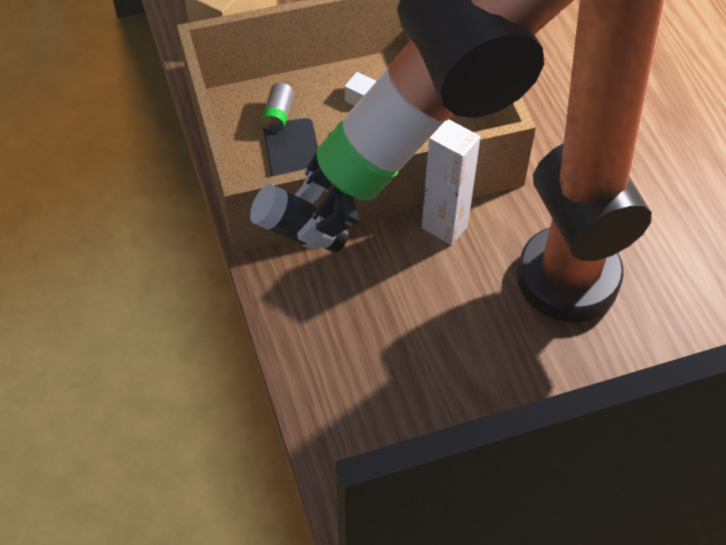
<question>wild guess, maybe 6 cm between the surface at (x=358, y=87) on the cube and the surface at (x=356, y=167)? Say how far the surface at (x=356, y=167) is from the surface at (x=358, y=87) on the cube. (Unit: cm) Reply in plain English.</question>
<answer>A straight line from the surface at (x=358, y=87) on the cube to the surface at (x=356, y=167) would be 54 cm long.</answer>
